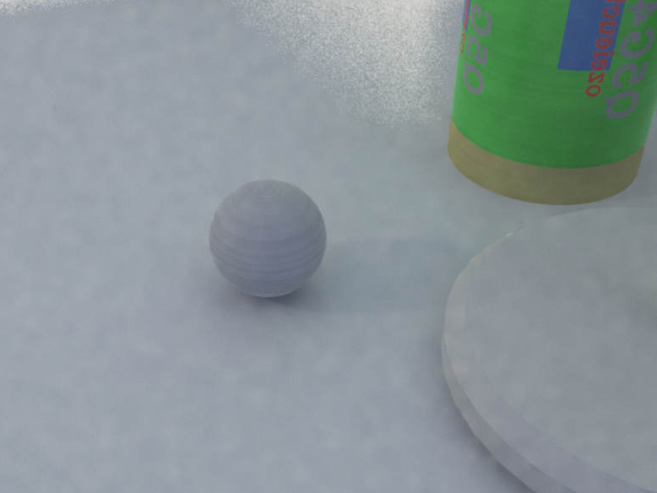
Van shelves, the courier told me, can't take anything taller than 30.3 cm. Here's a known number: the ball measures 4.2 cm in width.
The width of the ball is 4.2 cm.
